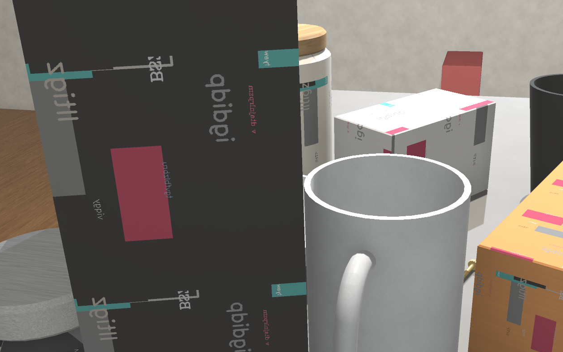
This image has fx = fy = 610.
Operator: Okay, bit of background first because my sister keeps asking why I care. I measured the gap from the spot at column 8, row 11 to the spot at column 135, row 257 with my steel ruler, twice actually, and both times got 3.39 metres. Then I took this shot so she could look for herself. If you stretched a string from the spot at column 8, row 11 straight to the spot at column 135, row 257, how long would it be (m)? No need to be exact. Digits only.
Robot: 3.39
